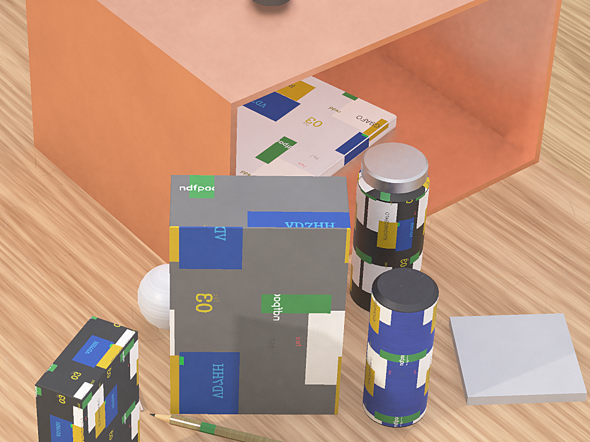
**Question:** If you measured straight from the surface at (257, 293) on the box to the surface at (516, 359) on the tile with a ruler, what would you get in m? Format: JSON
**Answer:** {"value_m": 0.26}

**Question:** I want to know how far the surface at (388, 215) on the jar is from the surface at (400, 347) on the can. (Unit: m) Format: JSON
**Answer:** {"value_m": 0.14}

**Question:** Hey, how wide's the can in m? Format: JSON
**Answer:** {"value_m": 0.05}

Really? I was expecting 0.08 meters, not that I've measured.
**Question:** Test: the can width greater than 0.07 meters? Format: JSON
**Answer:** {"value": false}

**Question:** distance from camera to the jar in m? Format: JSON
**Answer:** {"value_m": 1.63}

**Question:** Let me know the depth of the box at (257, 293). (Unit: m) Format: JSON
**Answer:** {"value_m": 1.52}

